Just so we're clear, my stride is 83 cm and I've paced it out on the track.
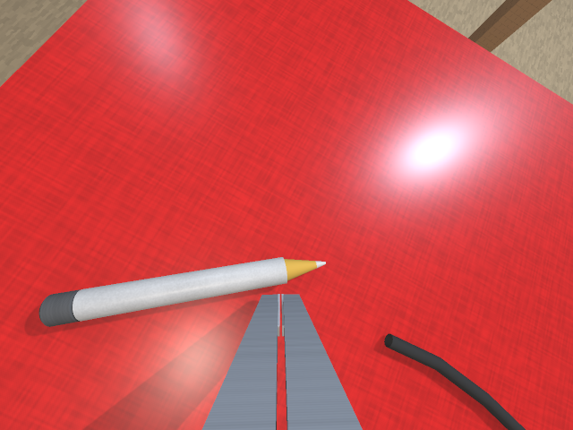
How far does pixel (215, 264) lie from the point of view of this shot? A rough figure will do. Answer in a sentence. It's roughly 11 cm from the lens.
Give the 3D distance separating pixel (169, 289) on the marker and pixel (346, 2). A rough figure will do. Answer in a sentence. I'd say 19 cm.
